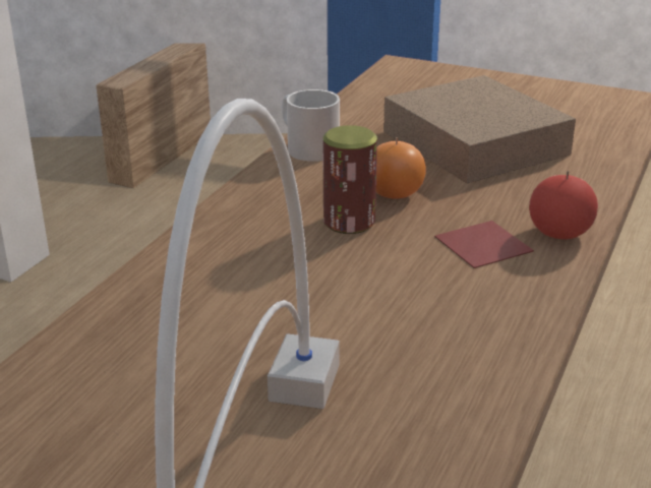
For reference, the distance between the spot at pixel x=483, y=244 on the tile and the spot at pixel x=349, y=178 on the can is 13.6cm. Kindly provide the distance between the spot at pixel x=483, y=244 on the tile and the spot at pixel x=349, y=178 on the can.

13.6cm

